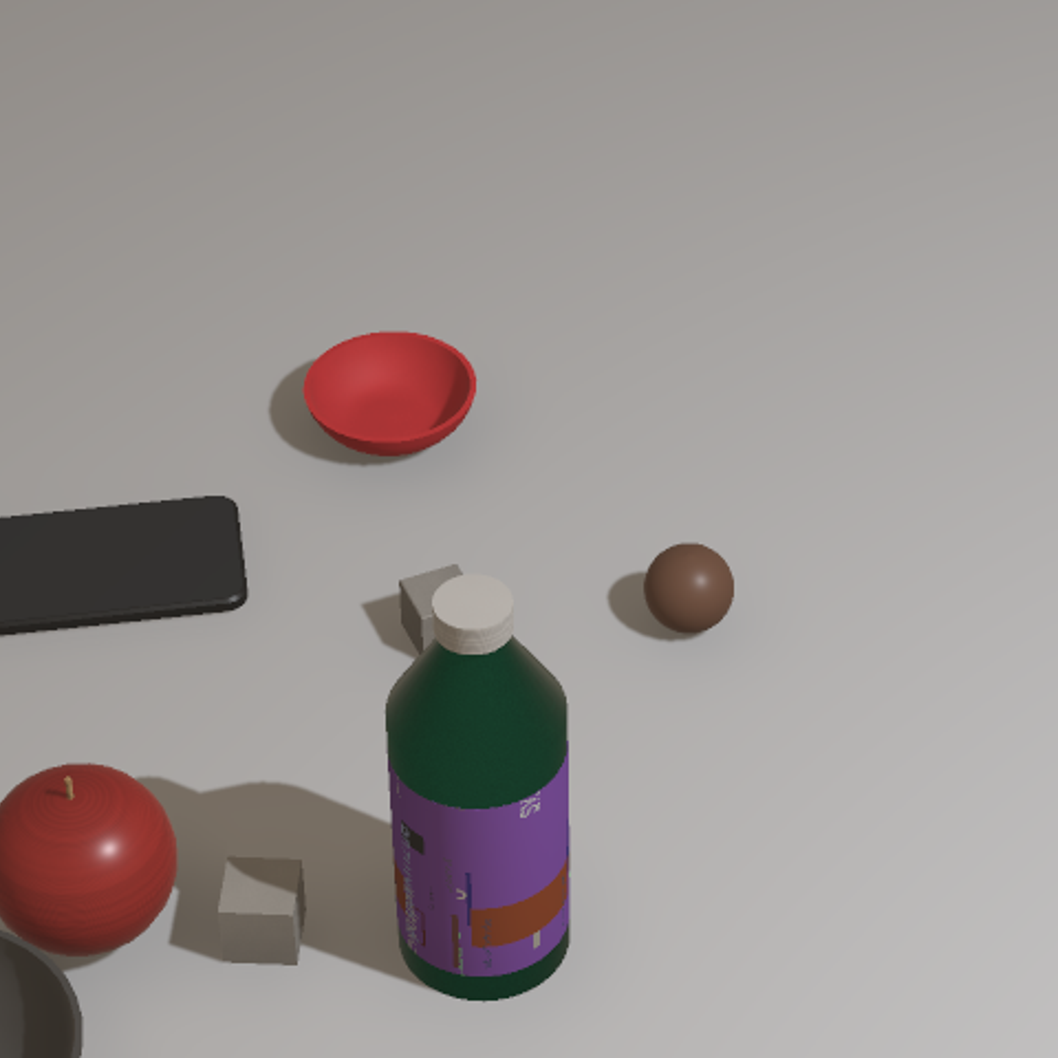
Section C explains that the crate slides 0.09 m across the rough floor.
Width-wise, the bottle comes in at 0.07 m.
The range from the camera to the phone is 1.59 m.
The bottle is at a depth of 1.34 m.
